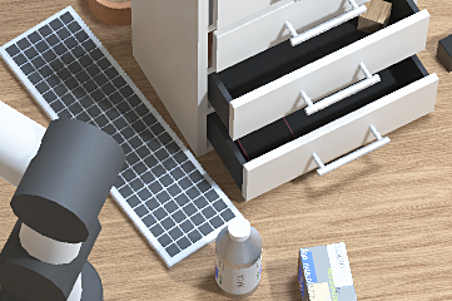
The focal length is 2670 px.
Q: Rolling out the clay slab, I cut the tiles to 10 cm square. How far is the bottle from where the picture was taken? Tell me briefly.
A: The distance from the camera to the bottle is 362 cm.
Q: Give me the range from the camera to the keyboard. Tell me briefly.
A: Relative to the camera, the keyboard sits at a depth of 383 cm.
